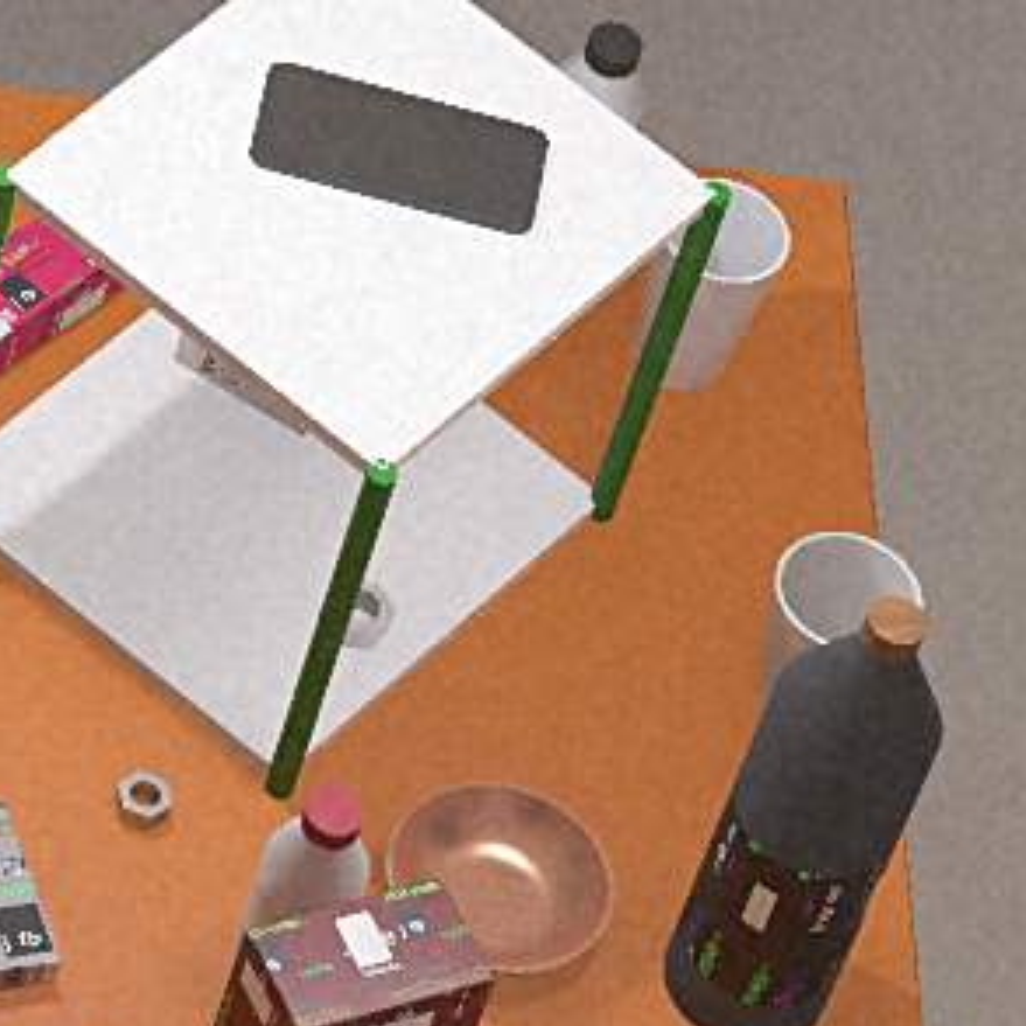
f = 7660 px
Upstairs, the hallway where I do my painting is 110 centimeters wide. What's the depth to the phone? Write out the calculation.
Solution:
True size ≈ 14.7 cm
Edges: (260, 111), (541, 185)
Apparent size = sqrt((541 - 260)^2 + (185 - 111)^2) = 291 px
Distance from the camera = focal length * true size / apparent size = 7660 * 14.7 / 291 = 386.9 cm
